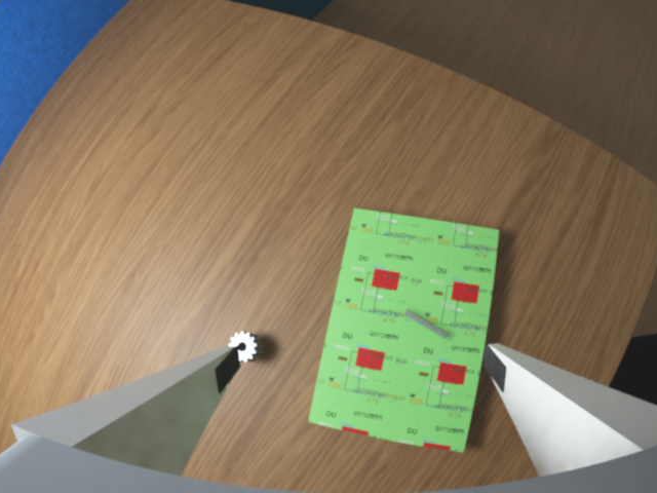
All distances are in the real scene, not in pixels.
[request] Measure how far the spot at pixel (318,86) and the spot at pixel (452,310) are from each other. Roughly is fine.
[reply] approx. 32 centimeters
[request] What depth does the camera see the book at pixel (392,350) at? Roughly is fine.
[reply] approx. 33 centimeters
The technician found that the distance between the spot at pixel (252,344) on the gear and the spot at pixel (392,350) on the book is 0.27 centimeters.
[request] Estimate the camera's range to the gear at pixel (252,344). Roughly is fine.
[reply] approx. 36 centimeters
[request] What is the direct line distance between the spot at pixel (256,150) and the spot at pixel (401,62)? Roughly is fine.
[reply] approx. 22 centimeters
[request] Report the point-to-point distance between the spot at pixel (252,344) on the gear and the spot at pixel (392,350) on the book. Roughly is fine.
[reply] It looks closer to 14 centimeters, so I'd double-check that 0.27 centimeters.
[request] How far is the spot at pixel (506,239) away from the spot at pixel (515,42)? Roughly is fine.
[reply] approx. 160 centimeters
